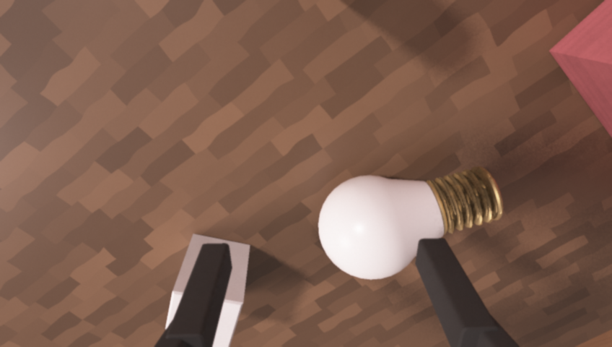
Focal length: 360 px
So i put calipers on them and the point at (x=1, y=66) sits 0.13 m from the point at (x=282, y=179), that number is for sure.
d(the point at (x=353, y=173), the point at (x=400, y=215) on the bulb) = 0.042 m
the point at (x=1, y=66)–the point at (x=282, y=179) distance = 0.13 m
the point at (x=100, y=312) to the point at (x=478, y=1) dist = 0.261 m
